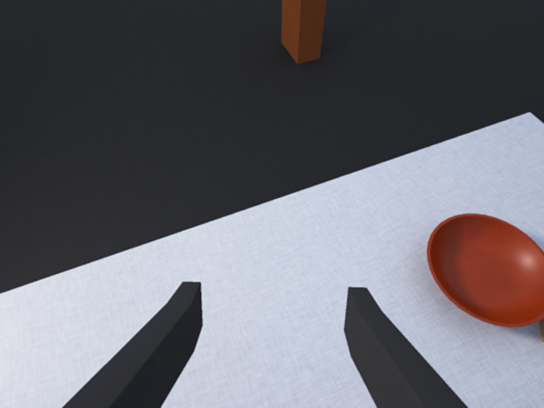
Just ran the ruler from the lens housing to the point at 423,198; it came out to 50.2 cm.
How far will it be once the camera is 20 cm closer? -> 30.2 cm
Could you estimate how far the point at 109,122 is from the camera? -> 199.6 cm
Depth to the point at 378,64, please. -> 226.5 cm
